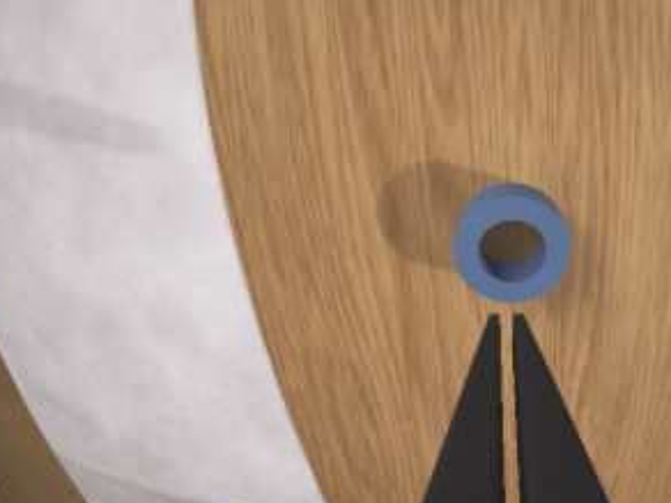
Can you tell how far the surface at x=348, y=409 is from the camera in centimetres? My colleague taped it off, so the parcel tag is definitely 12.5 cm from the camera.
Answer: 31.6 cm, roughly.
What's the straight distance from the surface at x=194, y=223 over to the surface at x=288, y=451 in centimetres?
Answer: Estimated: 18 cm.
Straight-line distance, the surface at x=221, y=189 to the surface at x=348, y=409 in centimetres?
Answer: It's about 15.7 cm.
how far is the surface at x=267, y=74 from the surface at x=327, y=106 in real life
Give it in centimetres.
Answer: That's roughly 3.5 cm.
